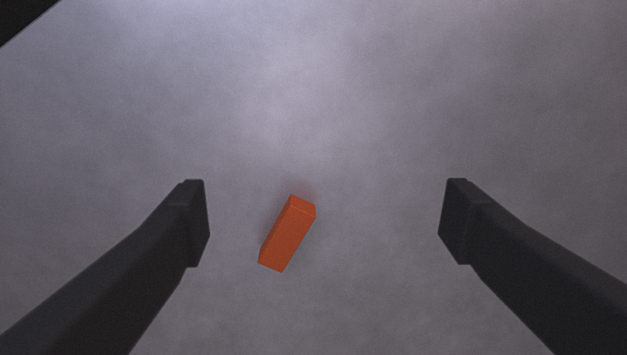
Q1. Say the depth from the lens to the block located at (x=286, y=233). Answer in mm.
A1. roughly 338 mm

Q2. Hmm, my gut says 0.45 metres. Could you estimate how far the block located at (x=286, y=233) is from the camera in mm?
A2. roughly 338 mm

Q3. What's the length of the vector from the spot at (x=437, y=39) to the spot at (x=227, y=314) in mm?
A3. roughly 363 mm

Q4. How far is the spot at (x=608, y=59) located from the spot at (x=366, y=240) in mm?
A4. roughly 269 mm

